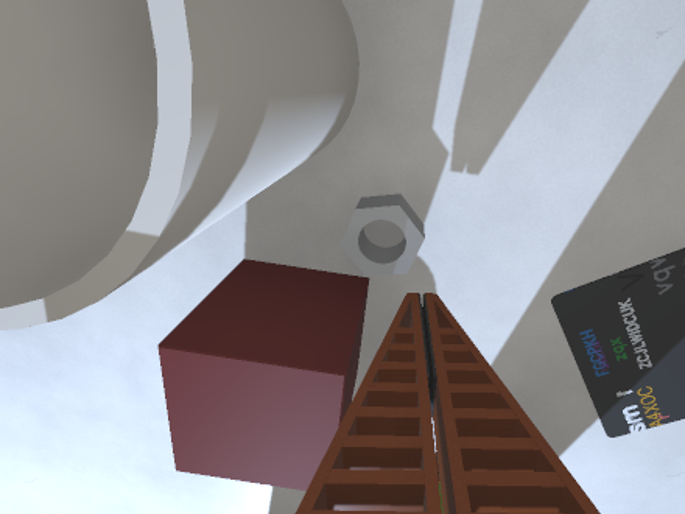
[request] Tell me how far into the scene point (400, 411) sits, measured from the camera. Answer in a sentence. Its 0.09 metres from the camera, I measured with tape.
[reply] Point (400, 411) is at a depth of 0.09 metres.
